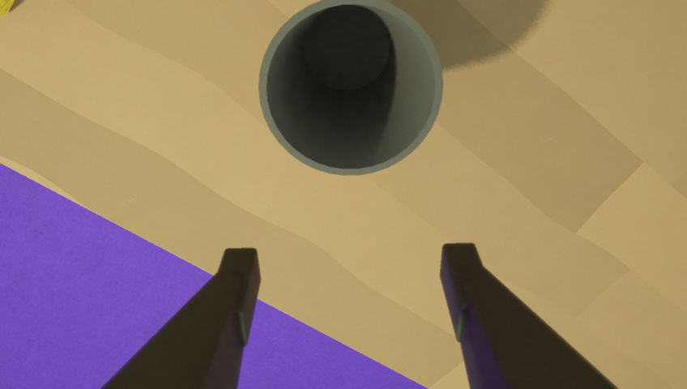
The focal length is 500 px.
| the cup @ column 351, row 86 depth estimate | 26.5 cm. |
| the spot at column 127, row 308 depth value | 127.5 cm. |
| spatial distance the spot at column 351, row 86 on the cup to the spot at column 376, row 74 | 1.4 cm. |
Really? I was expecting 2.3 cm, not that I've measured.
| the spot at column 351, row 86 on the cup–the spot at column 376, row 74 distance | 1.4 cm. |
